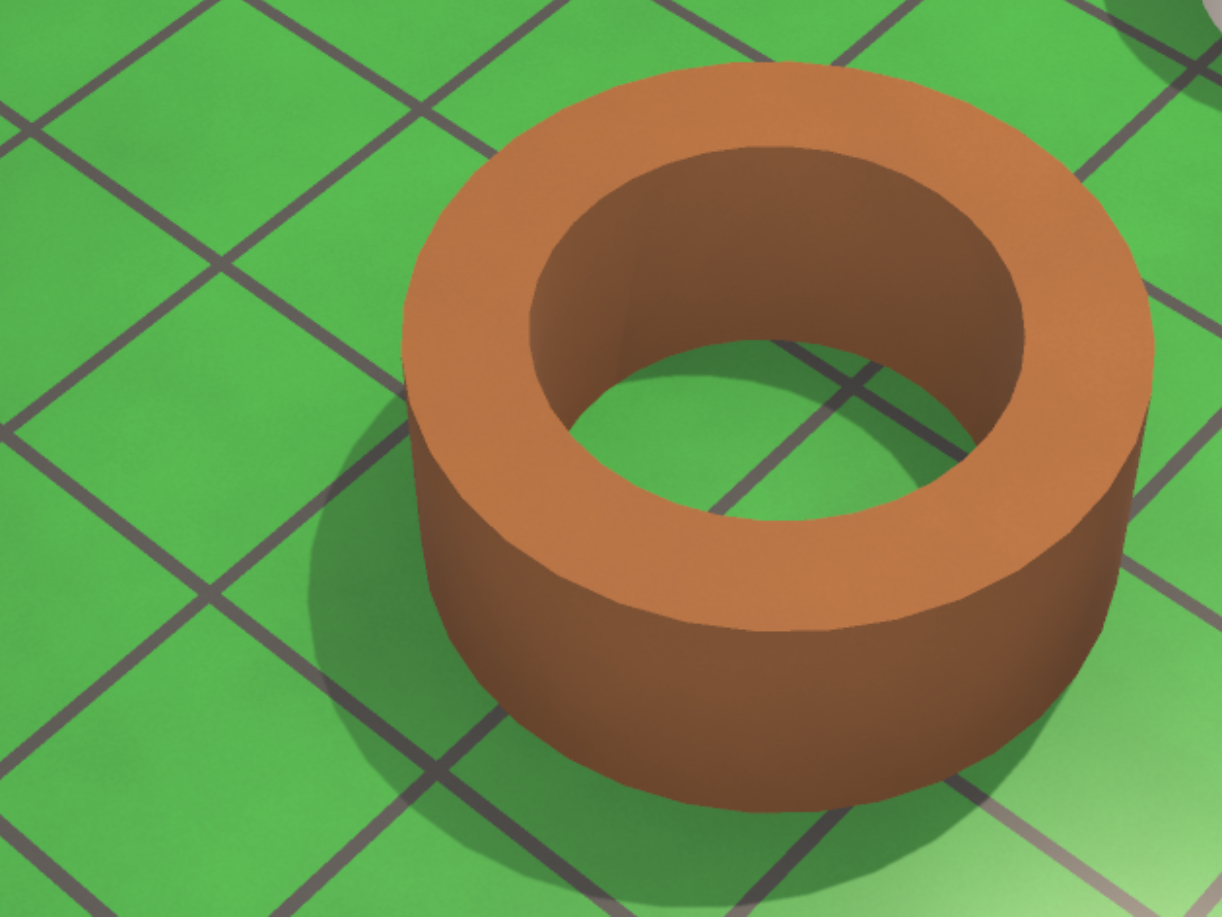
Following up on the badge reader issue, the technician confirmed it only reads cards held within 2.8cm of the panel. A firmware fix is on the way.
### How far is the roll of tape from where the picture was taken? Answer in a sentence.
The camera is 43.4cm from the roll of tape.

